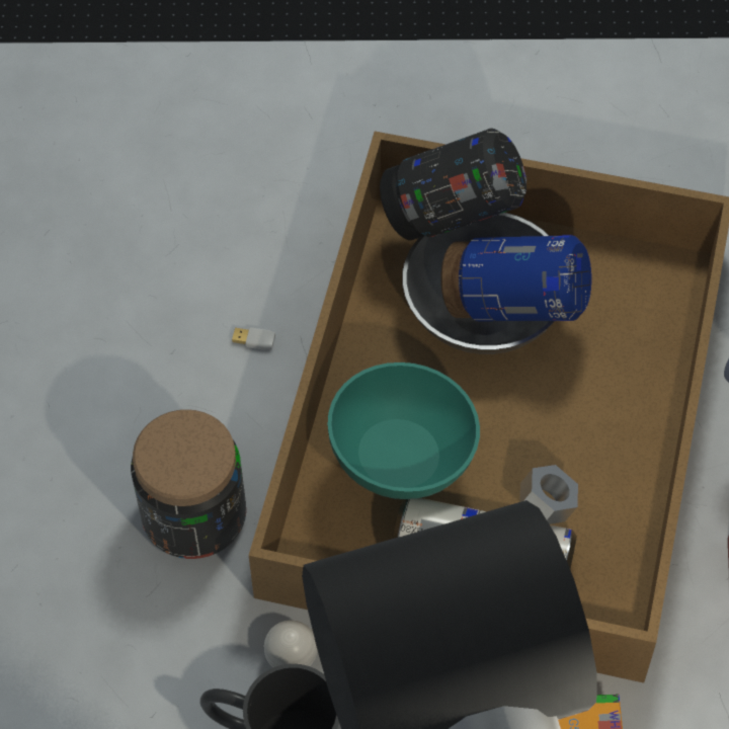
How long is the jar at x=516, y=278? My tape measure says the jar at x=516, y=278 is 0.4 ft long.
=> 0.4 ft.
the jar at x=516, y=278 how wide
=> 0.2 ft.
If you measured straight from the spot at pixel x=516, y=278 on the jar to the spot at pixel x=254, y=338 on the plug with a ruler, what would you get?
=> 0.8 ft.
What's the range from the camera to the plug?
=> 5.5 ft.
